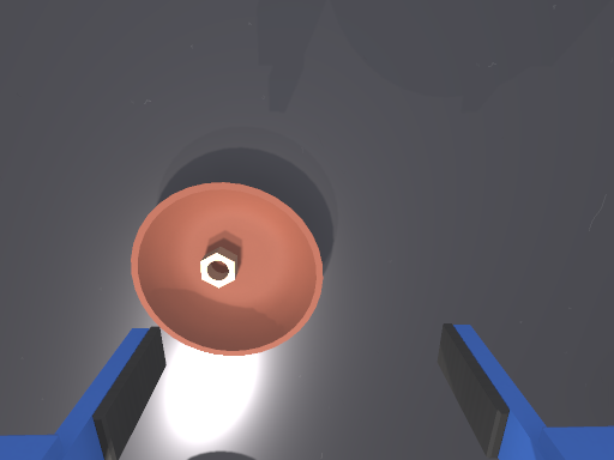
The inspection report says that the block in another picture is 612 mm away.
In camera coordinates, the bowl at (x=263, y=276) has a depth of 181 mm.
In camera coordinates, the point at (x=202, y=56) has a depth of 152 mm.
